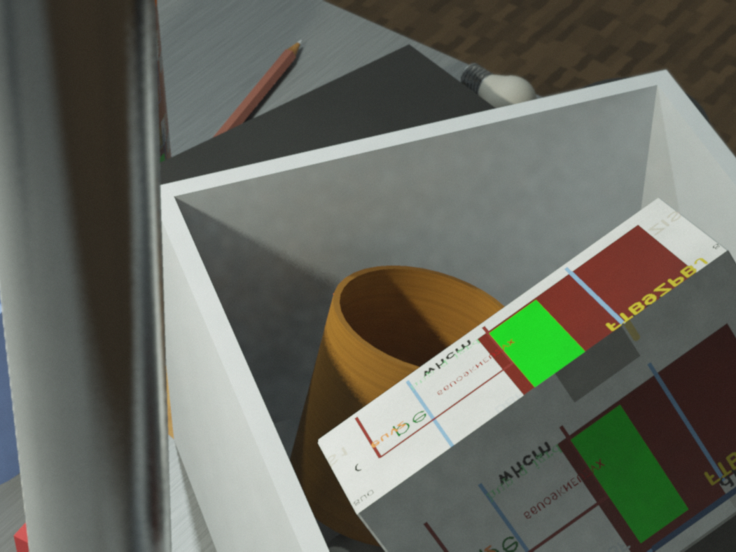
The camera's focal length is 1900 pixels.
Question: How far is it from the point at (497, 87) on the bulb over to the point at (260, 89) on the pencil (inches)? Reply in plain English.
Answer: It's about 5.8 inches.

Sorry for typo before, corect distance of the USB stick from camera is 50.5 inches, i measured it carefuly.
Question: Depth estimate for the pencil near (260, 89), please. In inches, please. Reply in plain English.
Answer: About 46.3 inches.

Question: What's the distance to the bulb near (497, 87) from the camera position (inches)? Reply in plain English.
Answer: Its depth is about 45.1 inches.

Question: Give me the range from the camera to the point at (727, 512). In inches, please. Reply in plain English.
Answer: 27.7 inches or so.

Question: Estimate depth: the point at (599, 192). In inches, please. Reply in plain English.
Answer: About 37.5 inches from the camera.

